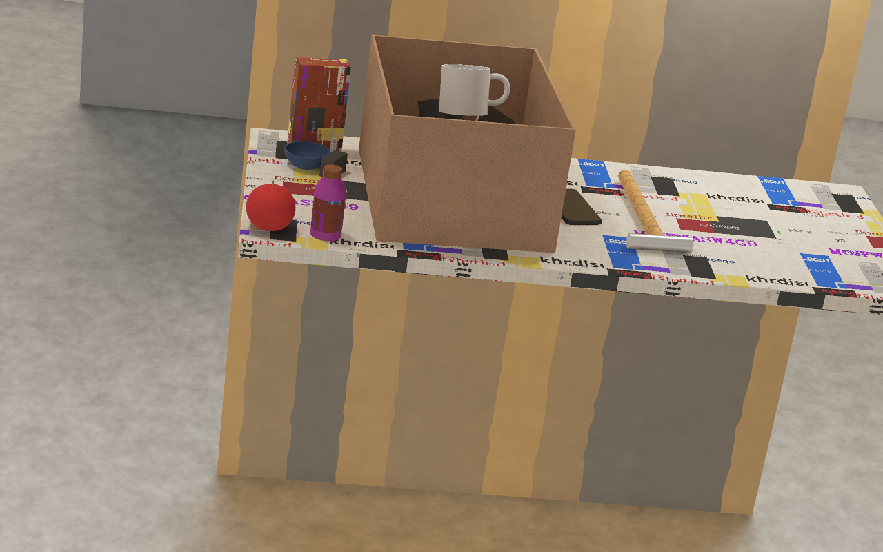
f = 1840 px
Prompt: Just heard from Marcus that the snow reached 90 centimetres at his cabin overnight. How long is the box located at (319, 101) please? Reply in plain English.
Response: About 15 centimetres, I think.

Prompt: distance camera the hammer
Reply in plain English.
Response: Roughly 316 centimetres.

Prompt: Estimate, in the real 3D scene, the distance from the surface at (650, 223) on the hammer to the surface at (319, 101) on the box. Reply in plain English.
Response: The distance is about 62 centimetres.

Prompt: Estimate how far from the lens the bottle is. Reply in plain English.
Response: The bottle sits about 296 centimetres away.

